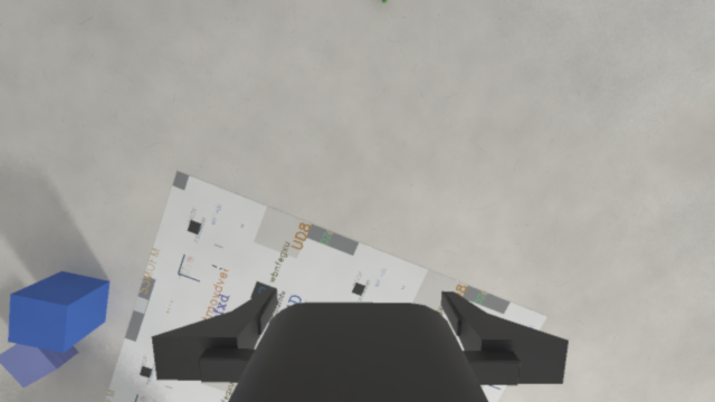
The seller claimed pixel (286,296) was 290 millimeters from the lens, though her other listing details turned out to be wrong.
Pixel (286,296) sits 227 millimeters from the camera.
